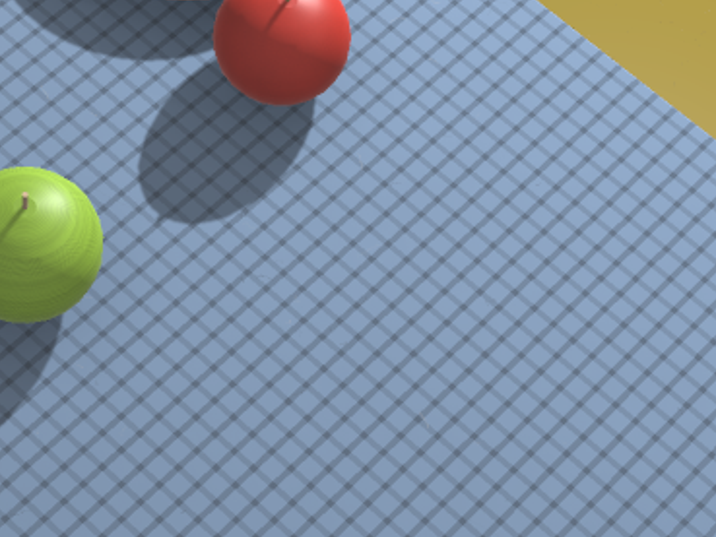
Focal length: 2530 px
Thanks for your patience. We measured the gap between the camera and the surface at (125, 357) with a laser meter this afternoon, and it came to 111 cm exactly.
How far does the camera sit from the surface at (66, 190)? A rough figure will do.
108 cm

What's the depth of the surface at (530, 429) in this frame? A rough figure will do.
112 cm

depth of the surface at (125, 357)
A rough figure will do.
111 cm

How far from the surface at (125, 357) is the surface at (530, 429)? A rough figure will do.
18 cm

